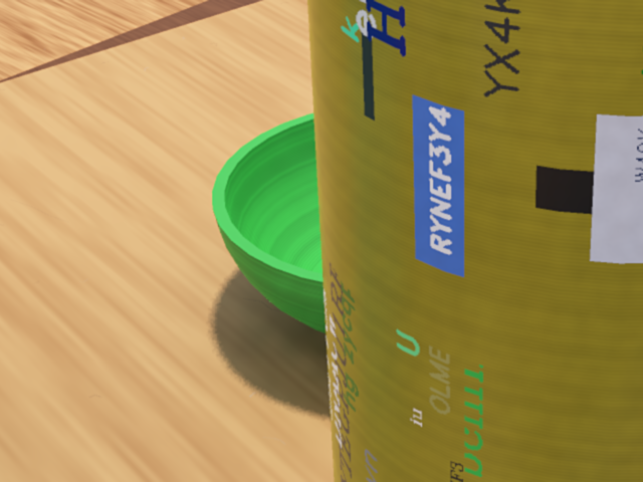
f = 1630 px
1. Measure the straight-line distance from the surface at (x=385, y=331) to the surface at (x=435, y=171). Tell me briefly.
Somewhere around 0.031 metres.
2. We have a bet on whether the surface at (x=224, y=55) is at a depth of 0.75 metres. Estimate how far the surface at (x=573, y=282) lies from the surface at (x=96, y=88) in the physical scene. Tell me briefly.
Straight line: 0.329 metres.
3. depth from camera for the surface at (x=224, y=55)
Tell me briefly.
Maybe 0.528 metres.
